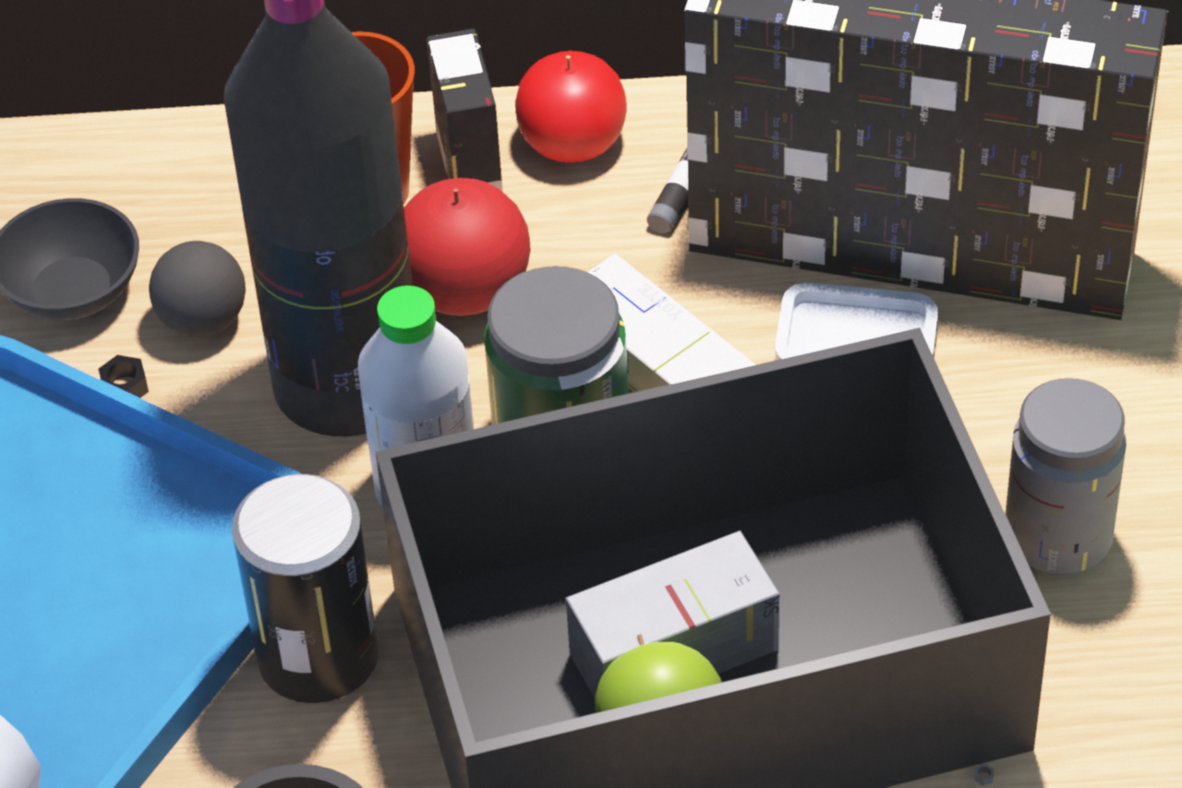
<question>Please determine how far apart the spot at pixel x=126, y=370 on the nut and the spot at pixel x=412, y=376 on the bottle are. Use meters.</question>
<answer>0.24 m</answer>
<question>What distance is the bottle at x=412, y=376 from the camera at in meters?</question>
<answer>1.73 m</answer>
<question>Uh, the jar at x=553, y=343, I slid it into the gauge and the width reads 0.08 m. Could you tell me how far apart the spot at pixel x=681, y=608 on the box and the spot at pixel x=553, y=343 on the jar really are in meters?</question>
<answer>0.17 m</answer>
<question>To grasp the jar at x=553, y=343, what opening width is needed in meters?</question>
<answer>0.08 m</answer>
